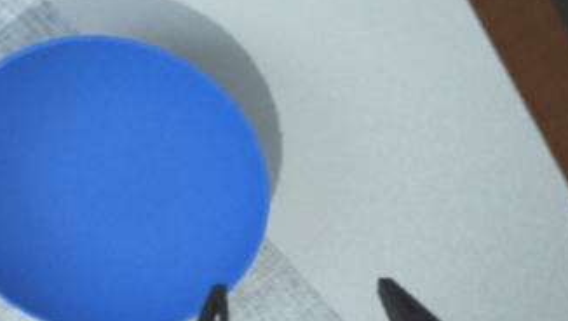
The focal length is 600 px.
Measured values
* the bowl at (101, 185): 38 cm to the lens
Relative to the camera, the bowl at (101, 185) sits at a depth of 38 cm.
